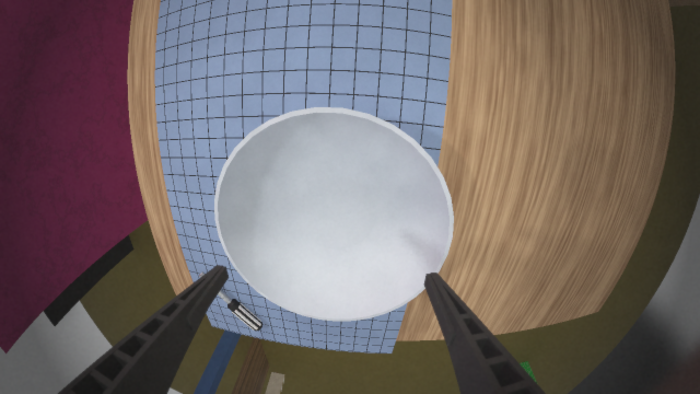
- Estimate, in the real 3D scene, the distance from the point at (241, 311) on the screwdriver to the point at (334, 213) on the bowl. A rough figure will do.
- 17cm
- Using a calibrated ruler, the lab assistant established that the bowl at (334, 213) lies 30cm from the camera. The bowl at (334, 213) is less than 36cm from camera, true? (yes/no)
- yes
